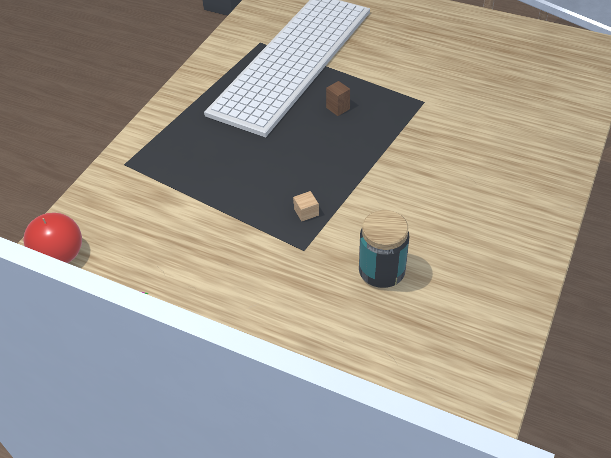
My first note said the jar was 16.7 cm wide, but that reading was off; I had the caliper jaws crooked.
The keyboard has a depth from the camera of 140.8 cm.
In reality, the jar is 6.7 cm wide.
